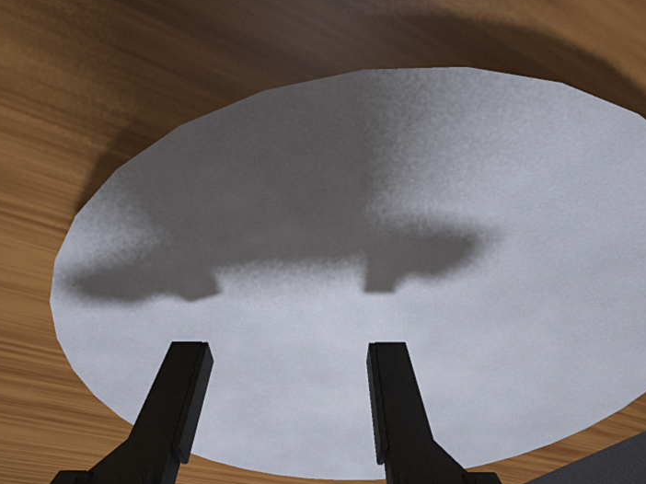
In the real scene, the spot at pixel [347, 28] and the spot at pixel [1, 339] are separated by 18.5 cm, point to point.
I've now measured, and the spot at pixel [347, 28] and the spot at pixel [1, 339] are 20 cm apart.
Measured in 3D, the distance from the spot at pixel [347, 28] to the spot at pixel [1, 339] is 20 cm.
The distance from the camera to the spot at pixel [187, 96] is 10.2 cm.
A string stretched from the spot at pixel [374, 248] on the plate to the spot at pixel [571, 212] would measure 6.1 cm.
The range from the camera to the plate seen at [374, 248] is 13.3 cm.
